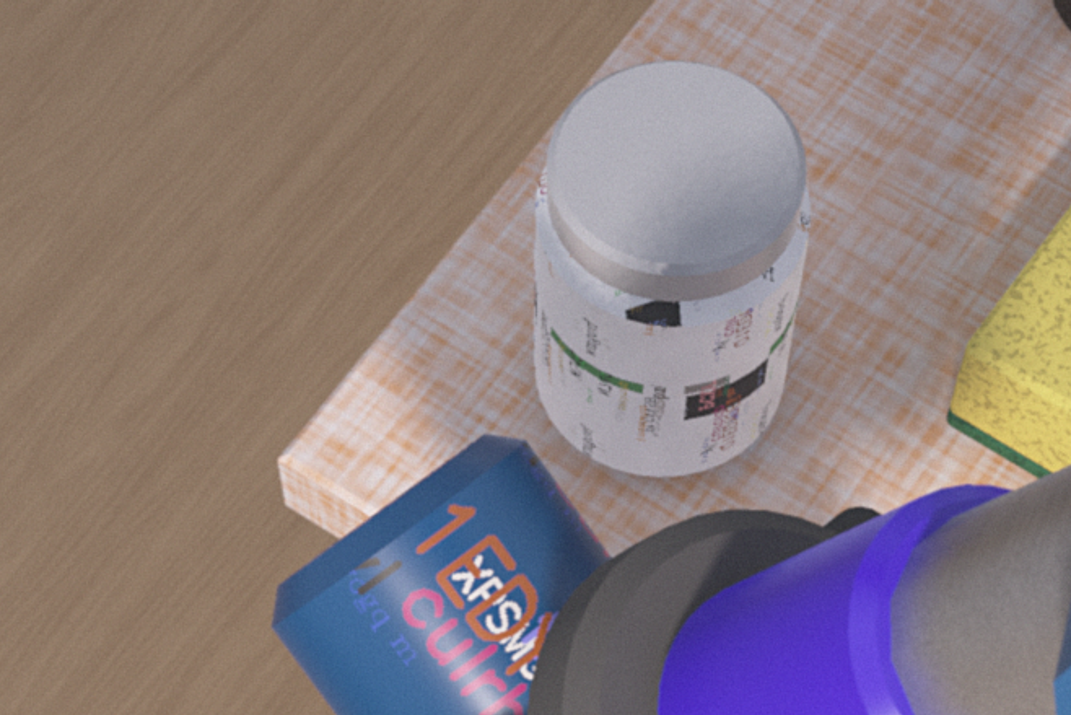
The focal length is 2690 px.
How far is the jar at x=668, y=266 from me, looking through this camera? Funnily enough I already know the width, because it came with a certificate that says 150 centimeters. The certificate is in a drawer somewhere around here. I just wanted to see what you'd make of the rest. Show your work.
150 centimeters can't be right, so I'll go by the picture.
Real size ≈ 6.4 cm
Edge pixels: (536, 268), (803, 268)
Apparent size = 803 − 536 = 267 px
Depth = focal length × real size / apparent size = 2690 × 6.4 / 267 = 64.5 cm
